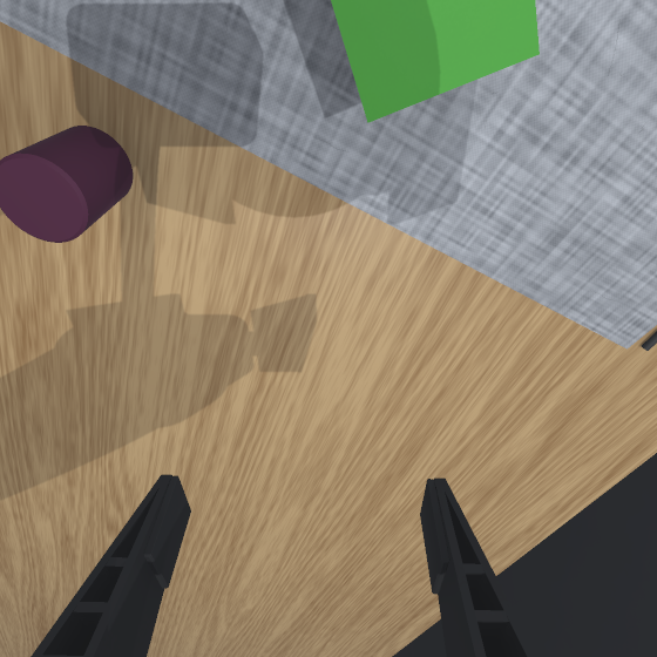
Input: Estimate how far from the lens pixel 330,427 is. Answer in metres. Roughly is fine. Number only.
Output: 0.31
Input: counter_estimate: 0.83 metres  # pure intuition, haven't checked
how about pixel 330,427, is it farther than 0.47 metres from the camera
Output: no
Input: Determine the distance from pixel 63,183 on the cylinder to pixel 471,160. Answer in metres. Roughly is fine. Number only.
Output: 0.17
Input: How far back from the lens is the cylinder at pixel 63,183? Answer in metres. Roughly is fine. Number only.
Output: 0.16
